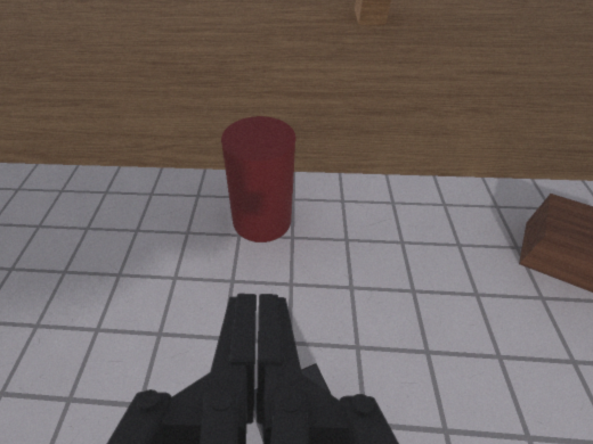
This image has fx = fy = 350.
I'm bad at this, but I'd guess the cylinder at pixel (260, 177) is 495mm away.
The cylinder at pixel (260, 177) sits 238mm from the camera.
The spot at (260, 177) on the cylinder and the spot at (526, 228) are 230mm apart.
